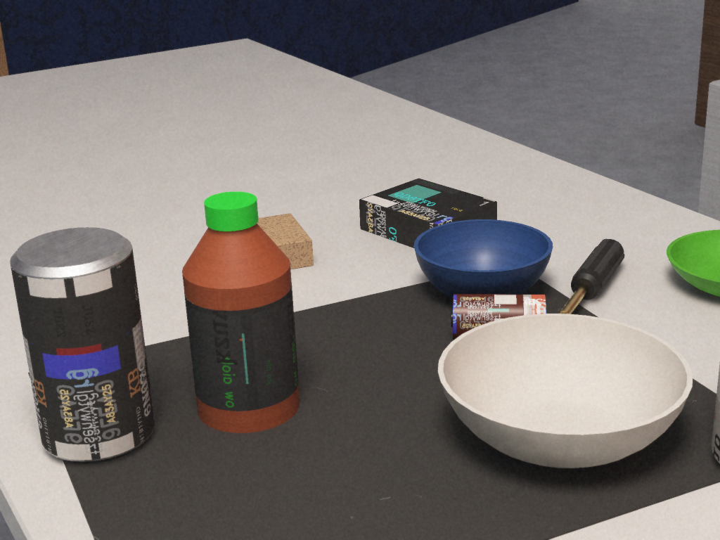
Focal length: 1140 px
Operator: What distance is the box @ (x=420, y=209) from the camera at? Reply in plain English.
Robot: The camera depth at the box @ (x=420, y=209) is 36.5 inches.
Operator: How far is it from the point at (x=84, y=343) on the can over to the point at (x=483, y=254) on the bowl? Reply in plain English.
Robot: As the crow flies, the point at (x=84, y=343) on the can to the point at (x=483, y=254) on the bowl is 14 inches.
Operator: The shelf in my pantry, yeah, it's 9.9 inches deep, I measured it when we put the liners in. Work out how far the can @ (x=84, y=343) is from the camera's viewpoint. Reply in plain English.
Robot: The camera is separated from the can @ (x=84, y=343) by 24.2 inches.
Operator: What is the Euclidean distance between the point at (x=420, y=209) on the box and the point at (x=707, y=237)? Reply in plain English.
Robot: Going straight from the point at (x=420, y=209) on the box to the point at (x=707, y=237) covers 8.9 inches.
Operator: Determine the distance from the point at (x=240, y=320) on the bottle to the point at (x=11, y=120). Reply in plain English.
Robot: The distance from the point at (x=240, y=320) on the bottle to the point at (x=11, y=120) is 31.2 inches.
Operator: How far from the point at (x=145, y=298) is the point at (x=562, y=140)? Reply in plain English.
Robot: The 3D distance between the point at (x=562, y=140) and the point at (x=145, y=298) comes to 109.2 inches.
